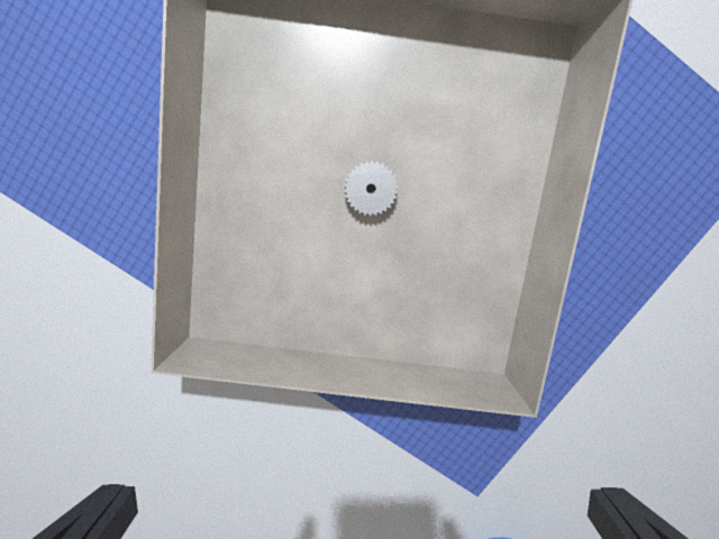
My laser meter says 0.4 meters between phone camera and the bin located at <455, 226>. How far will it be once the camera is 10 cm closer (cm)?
30 cm
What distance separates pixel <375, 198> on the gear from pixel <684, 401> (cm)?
37.1 cm
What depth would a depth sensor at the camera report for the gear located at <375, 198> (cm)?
37.4 cm
